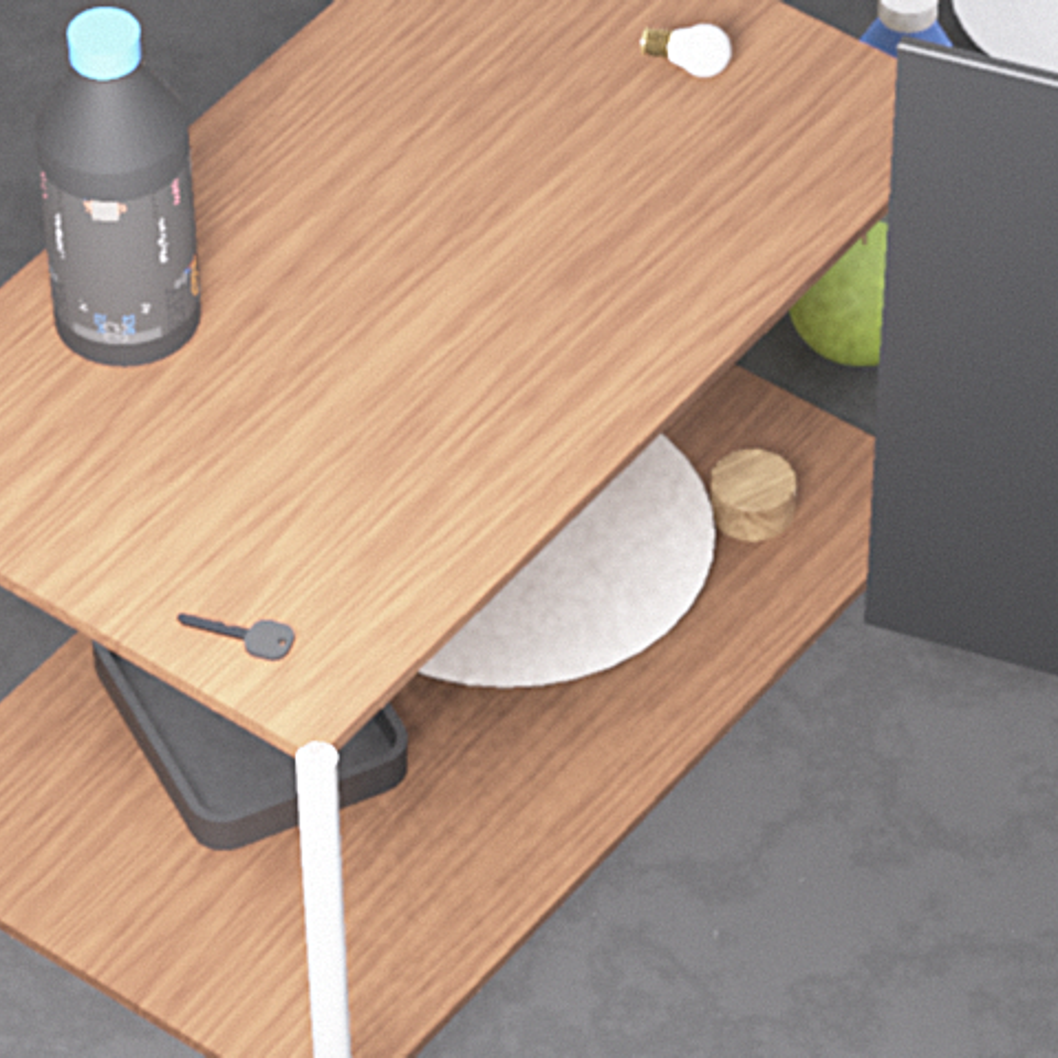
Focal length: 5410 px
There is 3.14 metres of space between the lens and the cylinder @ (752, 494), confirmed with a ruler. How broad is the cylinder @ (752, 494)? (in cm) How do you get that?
Distance = 314.0 cm (your figure)
Edges: (710, 494), (794, 494)
Size in the image = 794 - 710 = 84 px
Real size = distance · size in the image / focal length = 314.0 · 84 / 5410 = 4.9 cm
